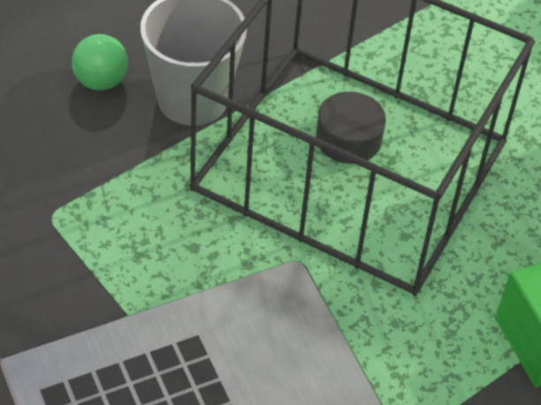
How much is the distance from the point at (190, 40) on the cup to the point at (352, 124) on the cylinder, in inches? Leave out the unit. 5.6
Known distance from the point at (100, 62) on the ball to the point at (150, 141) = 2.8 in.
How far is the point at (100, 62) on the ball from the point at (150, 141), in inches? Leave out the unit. 2.8
